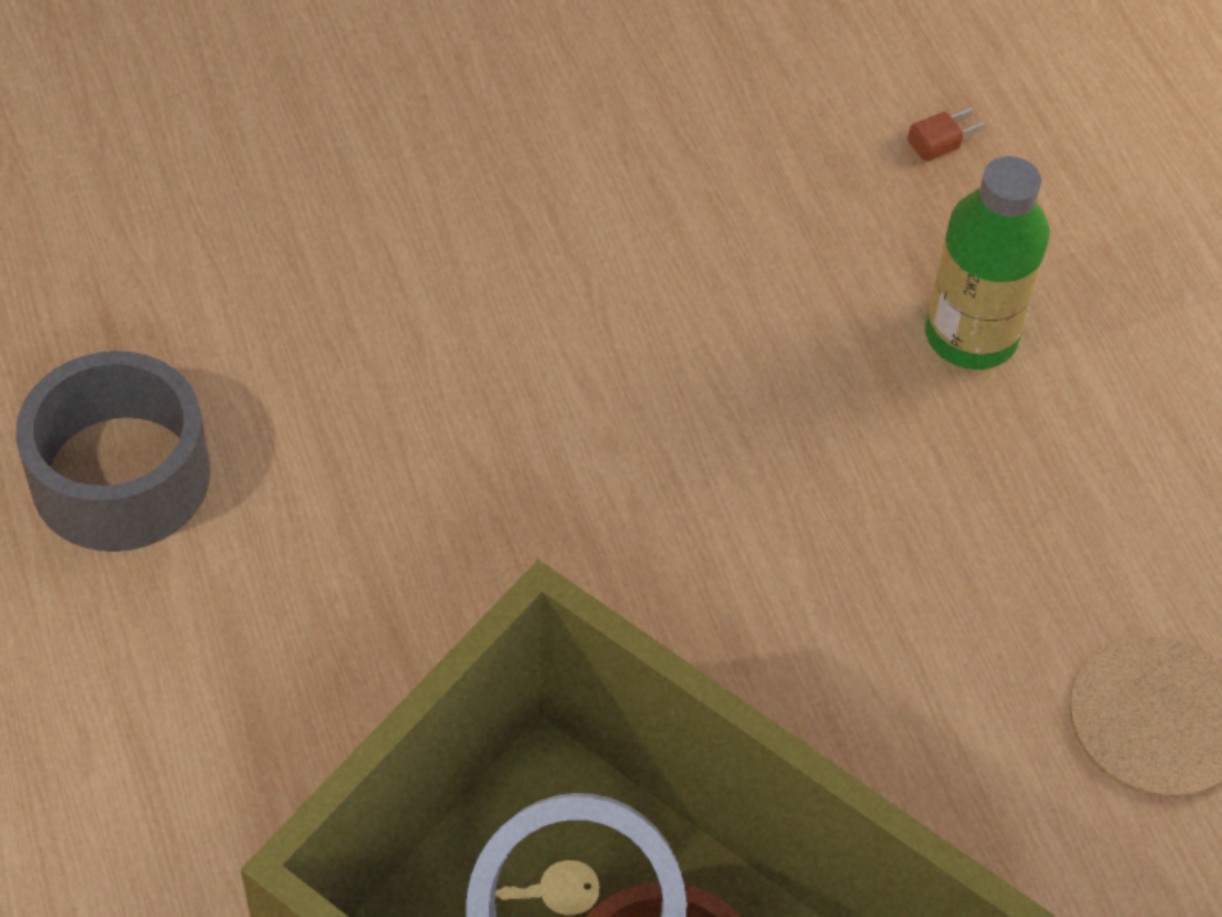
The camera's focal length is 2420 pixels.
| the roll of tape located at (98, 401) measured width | 0.091 metres |
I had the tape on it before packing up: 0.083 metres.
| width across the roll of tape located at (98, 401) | 0.083 metres |
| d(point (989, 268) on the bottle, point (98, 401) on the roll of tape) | 0.432 metres |
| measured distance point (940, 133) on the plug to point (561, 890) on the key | 0.476 metres |
